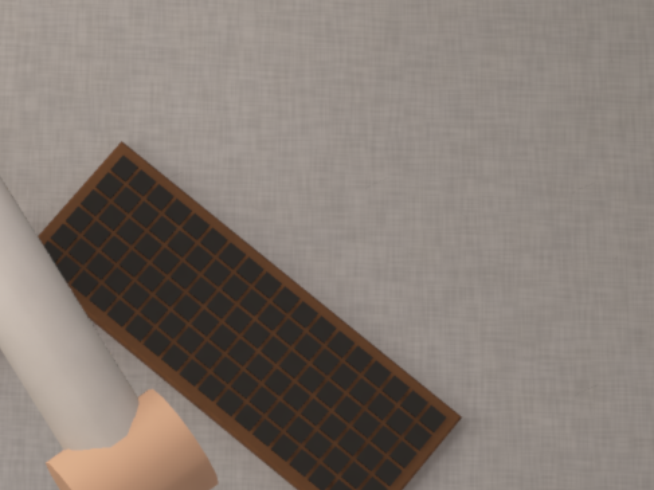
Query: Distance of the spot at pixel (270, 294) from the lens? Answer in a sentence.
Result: The camera is 1.91 m from the spot at pixel (270, 294).
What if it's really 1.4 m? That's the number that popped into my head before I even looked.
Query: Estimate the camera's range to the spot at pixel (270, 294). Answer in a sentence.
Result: Its depth is about 1.91 m.
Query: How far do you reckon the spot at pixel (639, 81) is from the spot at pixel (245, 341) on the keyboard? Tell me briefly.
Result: Close to 0.4 m.
